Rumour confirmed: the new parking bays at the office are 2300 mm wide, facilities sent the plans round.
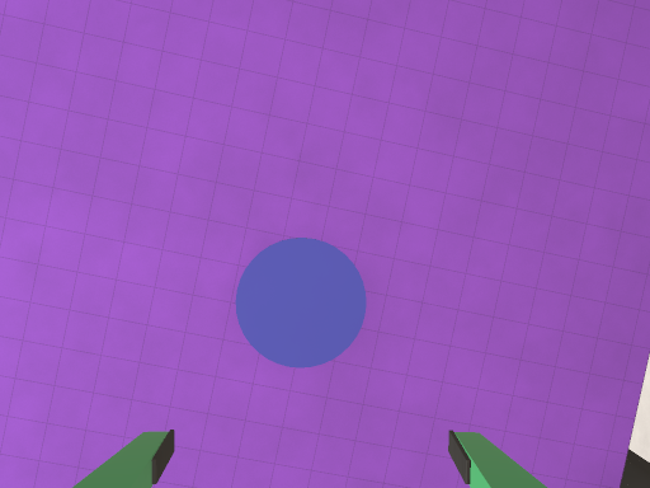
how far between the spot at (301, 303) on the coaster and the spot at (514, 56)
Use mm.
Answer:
They're about 233 mm apart.
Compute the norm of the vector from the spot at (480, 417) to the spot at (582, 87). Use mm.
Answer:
approx 251 mm
